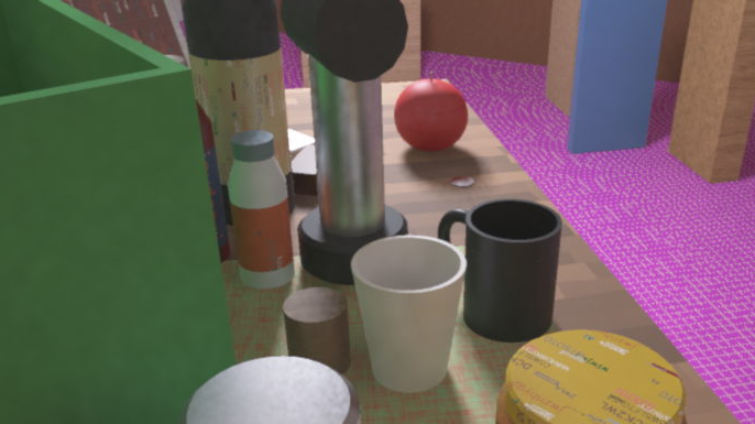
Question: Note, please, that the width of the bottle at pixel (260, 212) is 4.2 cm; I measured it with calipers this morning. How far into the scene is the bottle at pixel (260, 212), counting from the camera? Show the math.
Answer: True size ≈ 4.2 cm (given)
Endpoints: (231, 212), (288, 205)
Size in pixels = √((288 - 231)² + (212 - 205)²) = 57 px
Focal length ≈ 780 px
Distance = focal length × true size / size in pixels = 780 × 4.2 / 57 = 57.5 cm
